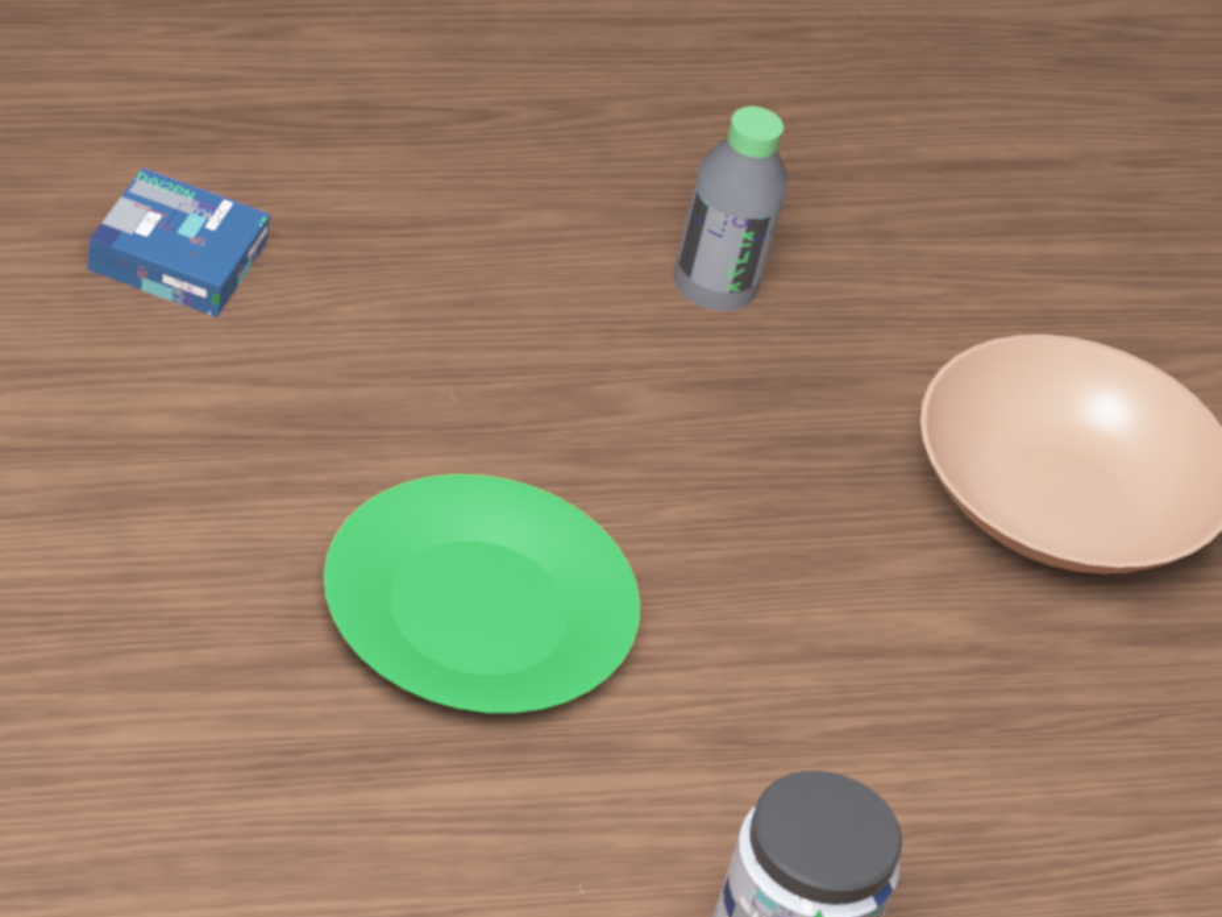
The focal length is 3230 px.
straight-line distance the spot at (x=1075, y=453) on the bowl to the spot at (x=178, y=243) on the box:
1.8 feet.
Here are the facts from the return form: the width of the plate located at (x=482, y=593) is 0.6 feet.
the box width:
0.3 feet.
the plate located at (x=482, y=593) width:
0.6 feet.
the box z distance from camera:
6.7 feet.
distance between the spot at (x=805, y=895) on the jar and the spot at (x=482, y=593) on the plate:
1.1 feet.
